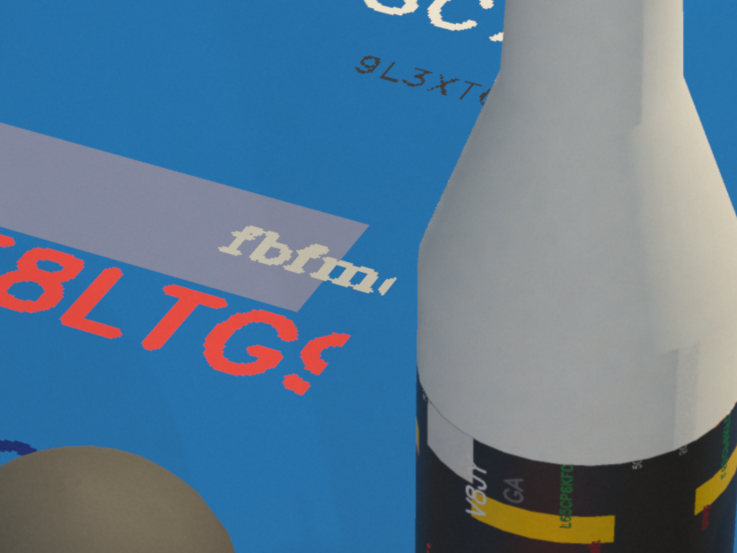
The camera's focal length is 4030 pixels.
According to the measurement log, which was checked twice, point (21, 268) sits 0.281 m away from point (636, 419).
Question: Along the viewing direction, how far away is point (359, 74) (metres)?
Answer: 1.023 m.

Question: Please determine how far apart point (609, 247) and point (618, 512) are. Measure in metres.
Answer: 0.054 m.

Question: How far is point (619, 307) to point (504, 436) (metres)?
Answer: 0.034 m.

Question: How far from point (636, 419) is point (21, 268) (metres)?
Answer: 0.281 m.

